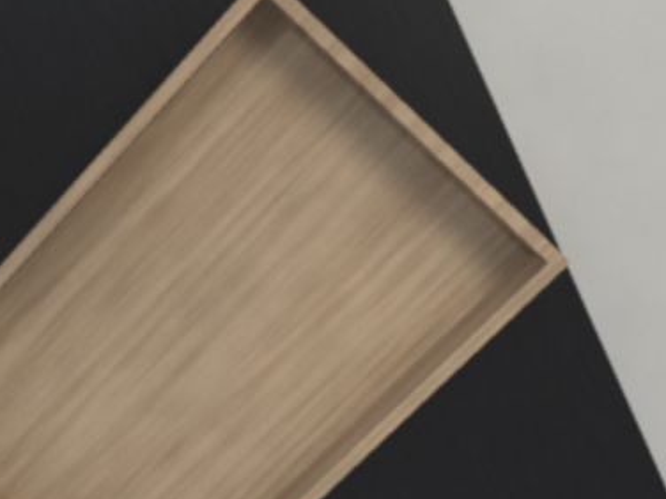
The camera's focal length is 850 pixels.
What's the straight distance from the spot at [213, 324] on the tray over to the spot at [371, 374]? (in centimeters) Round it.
about 5 cm
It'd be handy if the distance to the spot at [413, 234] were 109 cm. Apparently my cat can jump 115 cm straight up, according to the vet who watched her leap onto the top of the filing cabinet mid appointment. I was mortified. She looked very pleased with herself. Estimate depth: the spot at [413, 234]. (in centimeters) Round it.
about 26 cm
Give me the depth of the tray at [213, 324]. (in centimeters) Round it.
about 26 cm
